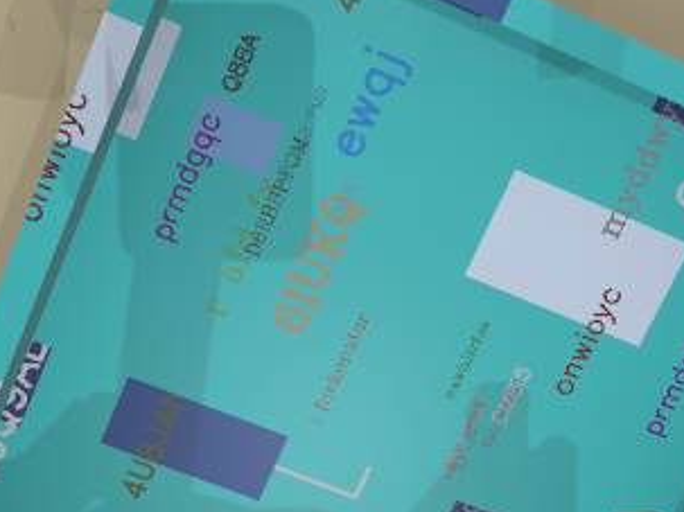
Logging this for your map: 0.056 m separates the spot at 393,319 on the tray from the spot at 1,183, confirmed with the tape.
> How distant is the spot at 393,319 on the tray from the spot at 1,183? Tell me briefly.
You said it's 0.056 m.
